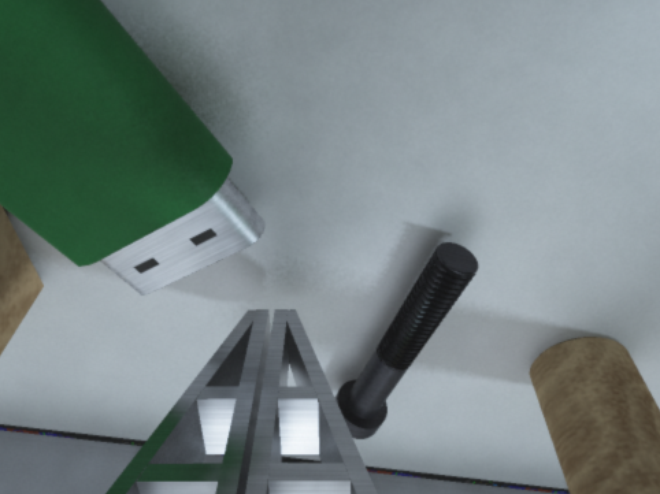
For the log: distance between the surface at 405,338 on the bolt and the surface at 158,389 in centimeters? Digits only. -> 6.8
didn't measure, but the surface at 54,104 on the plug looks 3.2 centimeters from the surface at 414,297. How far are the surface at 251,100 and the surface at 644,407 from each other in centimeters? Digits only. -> 9.1
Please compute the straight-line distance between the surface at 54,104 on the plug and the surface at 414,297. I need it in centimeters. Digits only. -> 6.4
